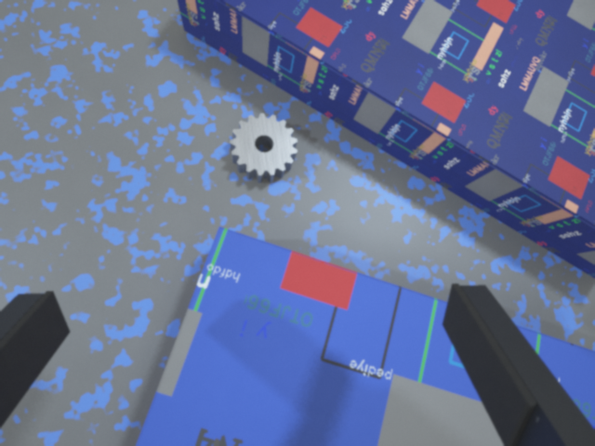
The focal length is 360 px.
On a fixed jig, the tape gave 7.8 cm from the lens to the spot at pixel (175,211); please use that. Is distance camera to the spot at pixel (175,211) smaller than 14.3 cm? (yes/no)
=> Yes
